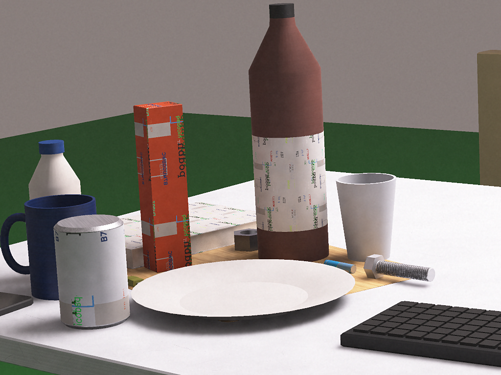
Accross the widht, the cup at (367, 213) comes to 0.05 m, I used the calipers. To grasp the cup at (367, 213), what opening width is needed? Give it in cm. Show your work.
True size = 5.0 cm (given)
So the width is 5.0 cm.
